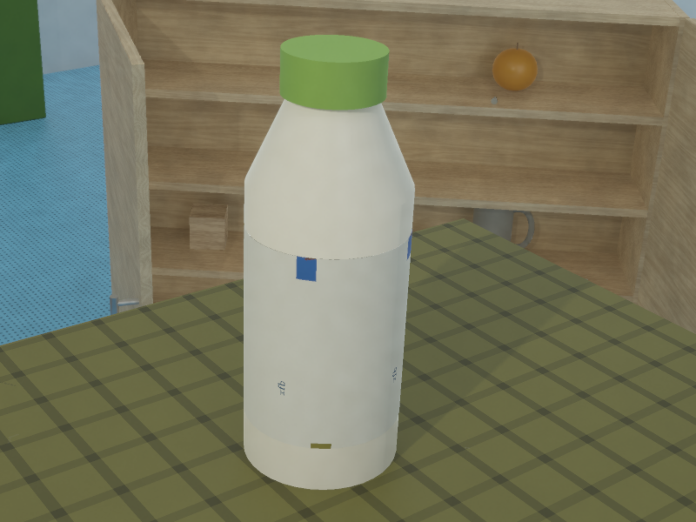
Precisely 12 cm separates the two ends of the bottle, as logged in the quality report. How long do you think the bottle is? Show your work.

Physical span = 12.0 cm, as given
No estimate is needed, so the answer is 12.0 cm.
